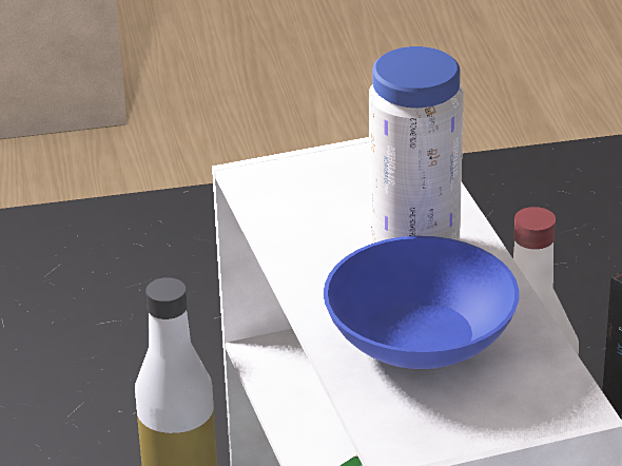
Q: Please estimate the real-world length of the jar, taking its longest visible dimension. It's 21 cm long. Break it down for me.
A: Actual size ≈ 21.0 cm (your figure)
Answer: 21.0 cm
